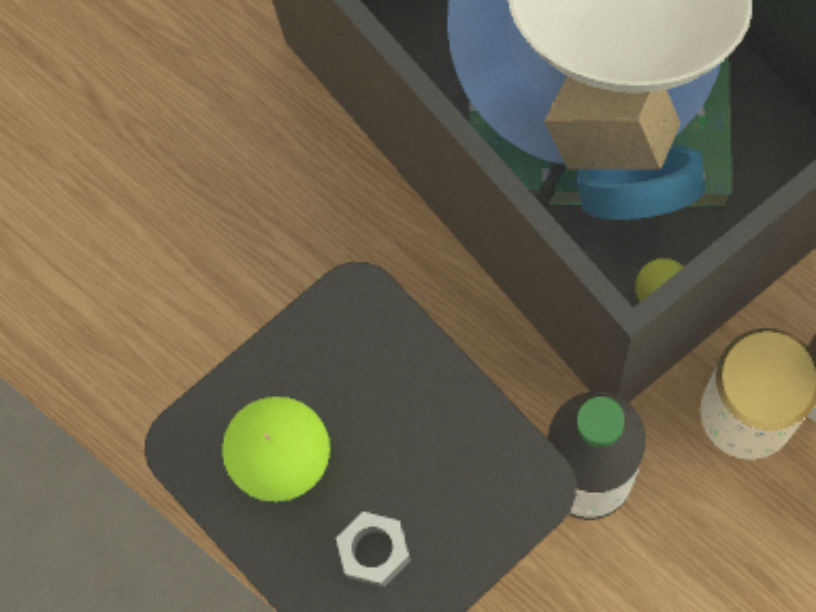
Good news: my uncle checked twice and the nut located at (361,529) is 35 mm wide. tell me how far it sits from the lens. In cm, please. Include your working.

True size = 3.5 cm (from the question)
Edges: (346, 574), (399, 525)
Size in pixels = √((399 − 346)² + (574 − 525)²) = 72 px
Focal length ≈ 1560 px
Depth = focal length × true size ÷ size in pixels = 1560 × 3.5 ÷ 72 = 75.8 cm
